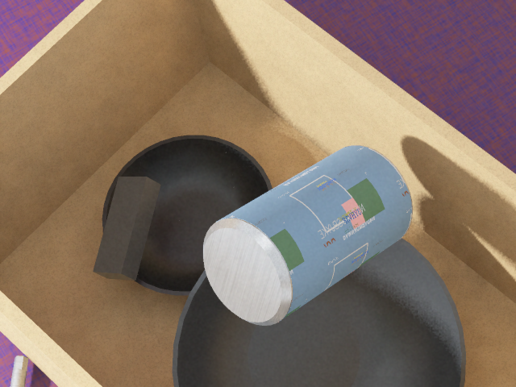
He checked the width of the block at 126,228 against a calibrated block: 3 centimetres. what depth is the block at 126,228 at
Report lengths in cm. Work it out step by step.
Real size = 3.0 cm (given)
Edge pixels: (106, 222), (147, 233)
Apparent size = sqrt((147 - 106)**2 + (233 - 222)**2) = 42 px
Focal length ~ 1430 px
Depth = focal length * real size / apparent size = 1430 * 3.0 / 42 = 102.1 cm
